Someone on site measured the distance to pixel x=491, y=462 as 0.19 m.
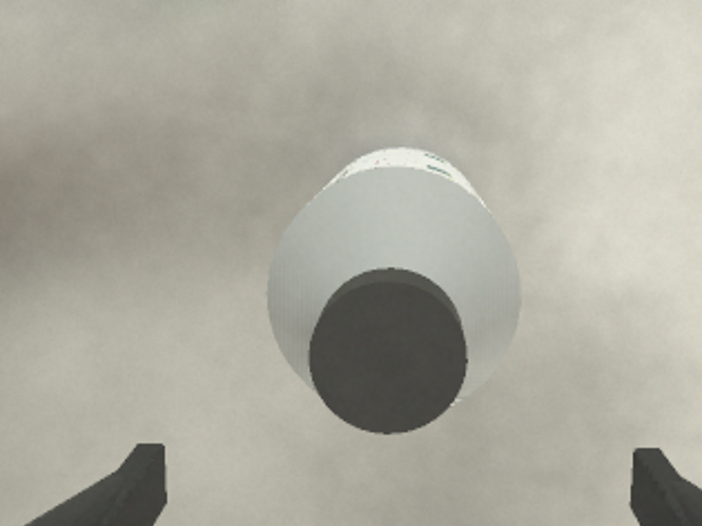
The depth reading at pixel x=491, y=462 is 0.19 m.
